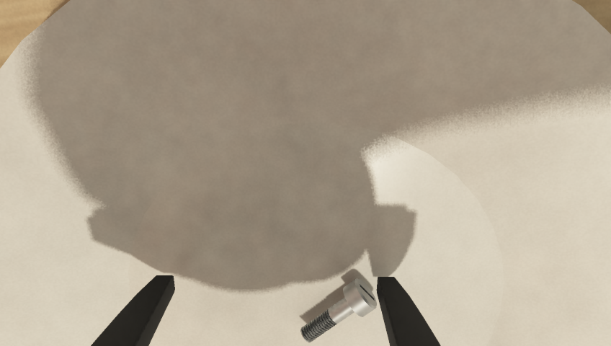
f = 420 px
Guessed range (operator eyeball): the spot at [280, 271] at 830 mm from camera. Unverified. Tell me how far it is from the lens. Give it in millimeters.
Around 143 mm
